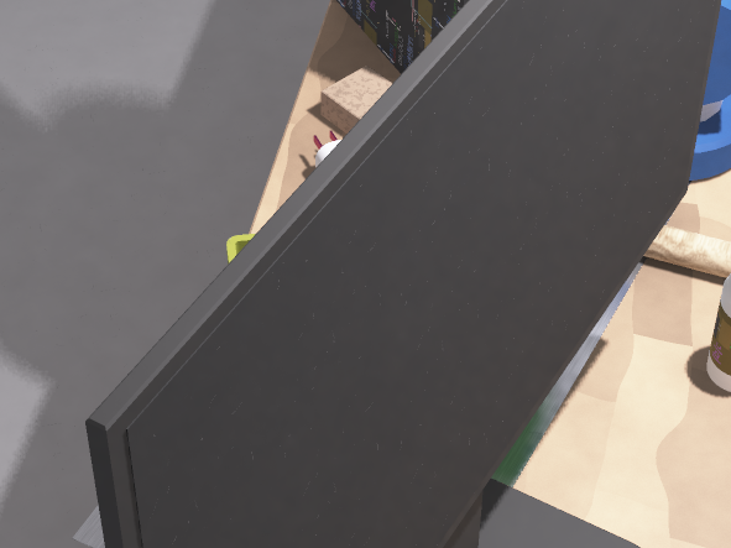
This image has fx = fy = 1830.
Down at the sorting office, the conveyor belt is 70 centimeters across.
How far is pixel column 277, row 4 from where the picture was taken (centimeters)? 251
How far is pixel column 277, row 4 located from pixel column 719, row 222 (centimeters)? 130
